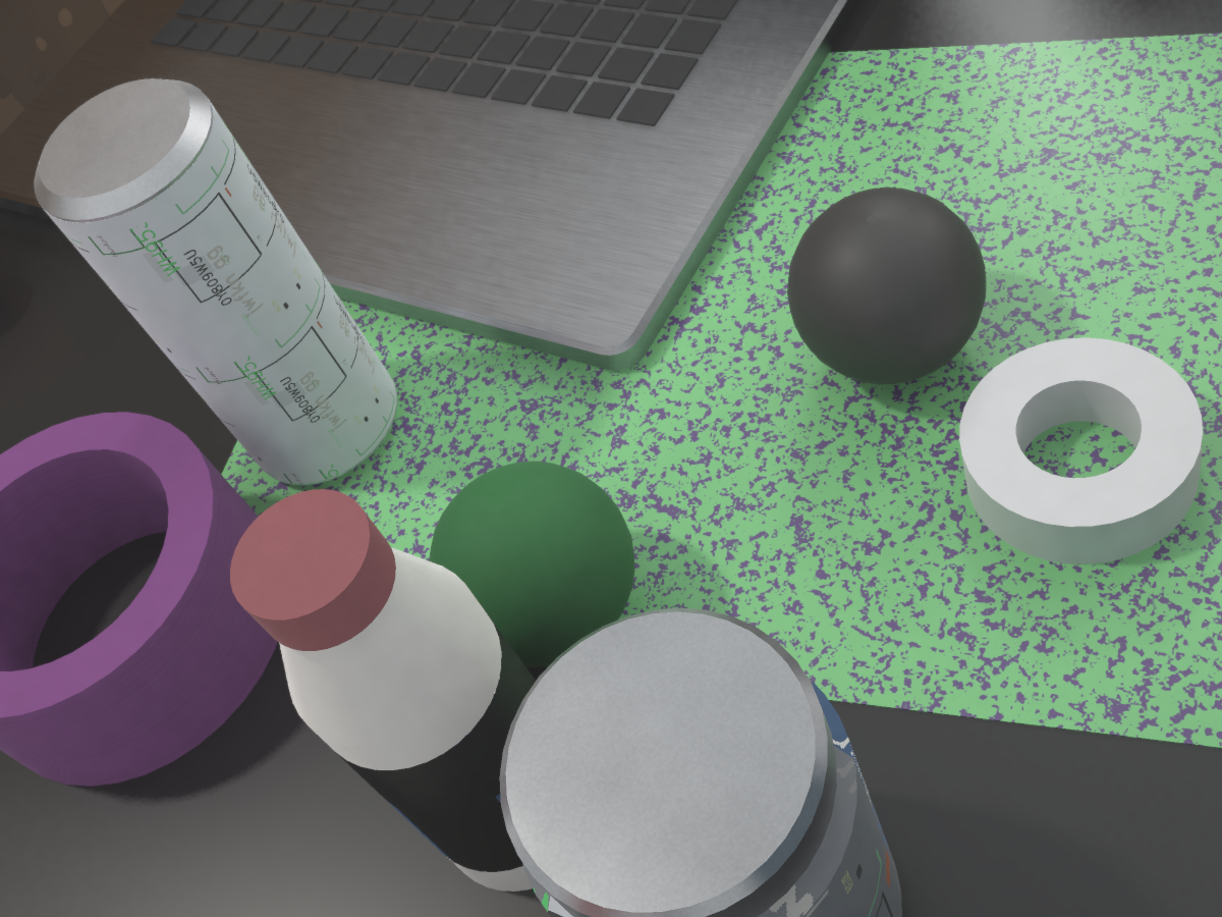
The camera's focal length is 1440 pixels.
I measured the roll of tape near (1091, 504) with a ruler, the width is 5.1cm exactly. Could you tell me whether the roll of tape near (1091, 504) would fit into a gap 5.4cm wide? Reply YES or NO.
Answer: YES.
